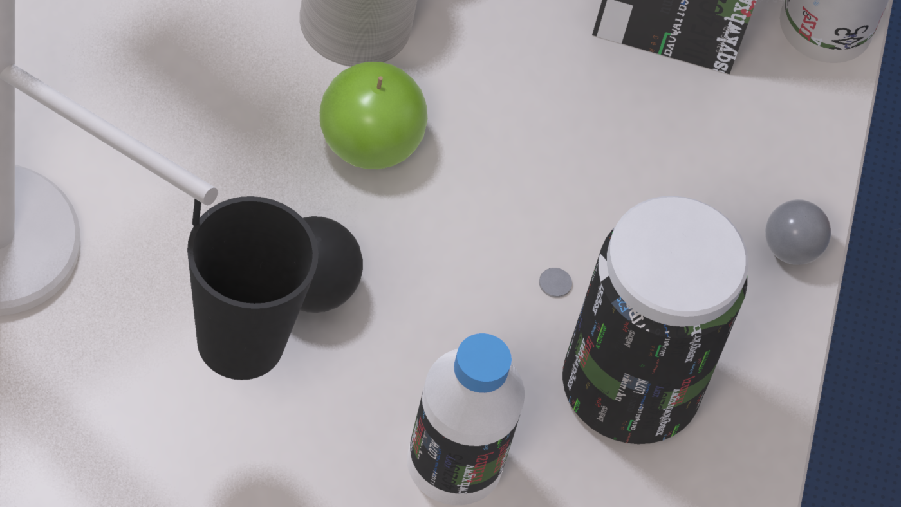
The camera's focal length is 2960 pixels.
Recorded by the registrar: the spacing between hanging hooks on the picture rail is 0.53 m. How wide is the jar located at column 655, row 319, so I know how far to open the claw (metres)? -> 0.08
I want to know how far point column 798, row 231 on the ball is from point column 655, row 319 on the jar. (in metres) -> 0.2
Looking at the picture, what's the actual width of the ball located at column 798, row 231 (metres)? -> 0.04
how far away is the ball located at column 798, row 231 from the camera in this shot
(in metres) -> 1.78
